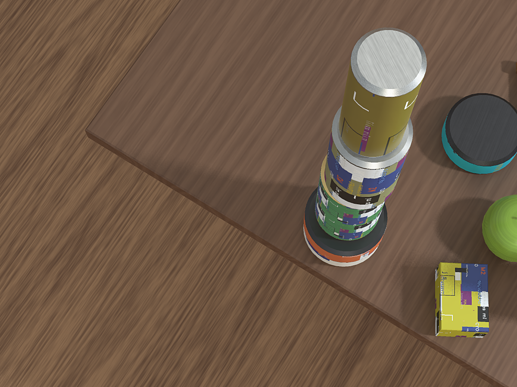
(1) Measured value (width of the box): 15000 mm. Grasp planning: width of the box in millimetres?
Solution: About 54 mm, going by the photo. Is 15000 mm a typo?
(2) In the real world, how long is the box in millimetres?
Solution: 76 mm
